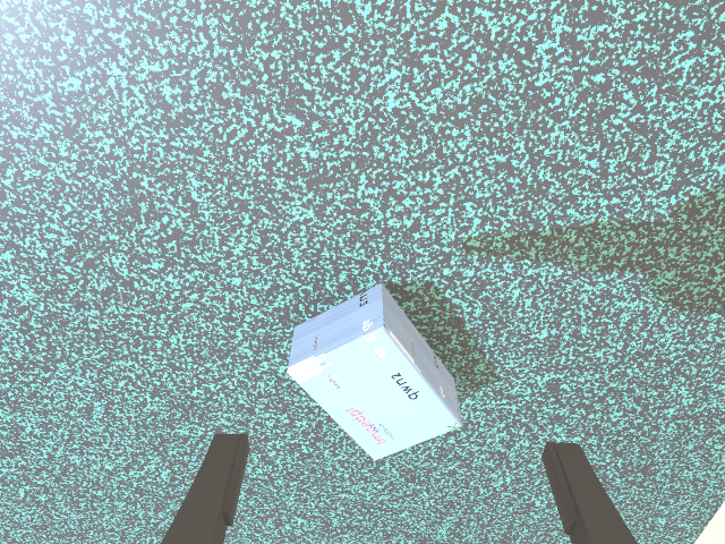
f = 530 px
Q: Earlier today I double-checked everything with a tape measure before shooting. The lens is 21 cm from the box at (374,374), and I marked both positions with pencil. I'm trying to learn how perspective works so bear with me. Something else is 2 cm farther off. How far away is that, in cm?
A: 23 cm
